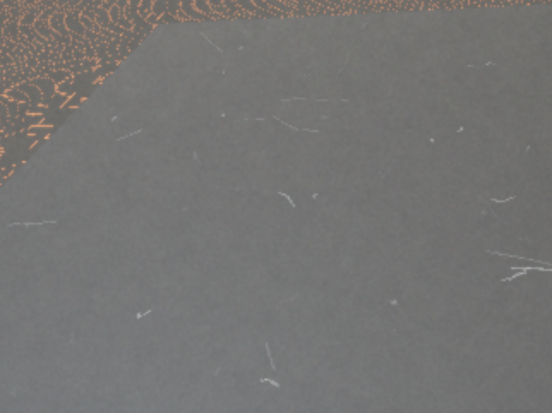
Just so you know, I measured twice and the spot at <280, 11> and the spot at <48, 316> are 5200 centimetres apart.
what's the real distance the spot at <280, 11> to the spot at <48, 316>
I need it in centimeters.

I think there's been a mix-up: it looks like 212.6 centimetres, not 5200 centimetres.

